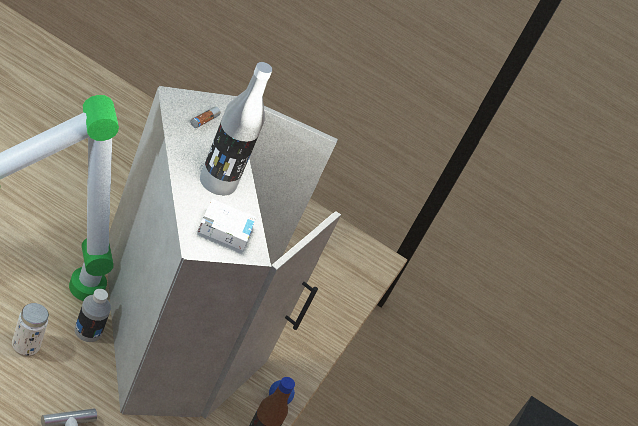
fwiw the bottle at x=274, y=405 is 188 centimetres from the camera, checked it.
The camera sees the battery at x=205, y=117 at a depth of 187 centimetres.
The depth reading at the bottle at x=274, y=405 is 188 centimetres.
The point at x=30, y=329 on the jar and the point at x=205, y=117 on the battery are 41 centimetres apart.
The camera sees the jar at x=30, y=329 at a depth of 189 centimetres.
